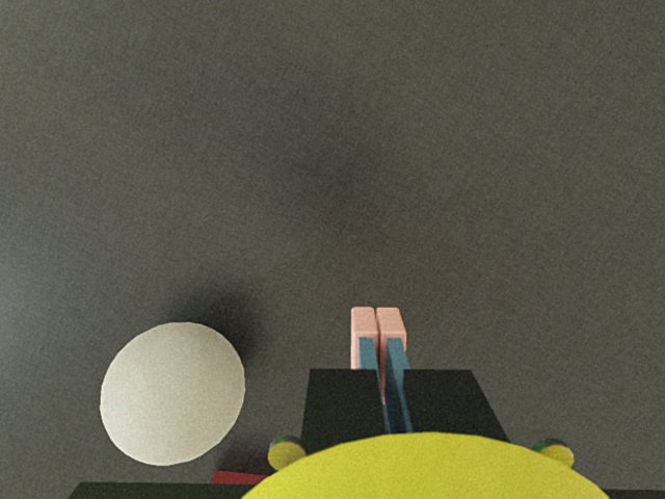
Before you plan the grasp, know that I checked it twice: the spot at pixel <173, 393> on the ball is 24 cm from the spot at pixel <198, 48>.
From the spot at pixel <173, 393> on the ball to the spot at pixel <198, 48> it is 24 cm.
